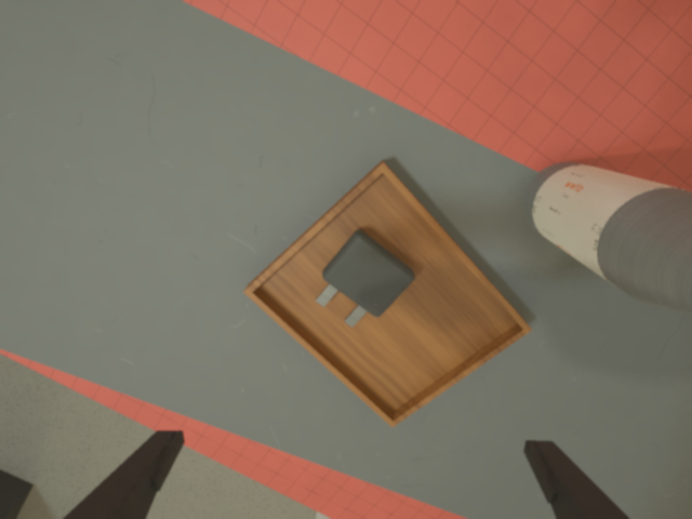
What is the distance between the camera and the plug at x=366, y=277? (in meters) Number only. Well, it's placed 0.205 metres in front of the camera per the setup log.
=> 0.205
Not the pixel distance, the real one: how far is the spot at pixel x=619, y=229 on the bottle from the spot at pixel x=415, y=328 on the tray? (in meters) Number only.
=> 0.119
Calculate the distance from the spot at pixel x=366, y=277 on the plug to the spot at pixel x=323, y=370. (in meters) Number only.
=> 0.072
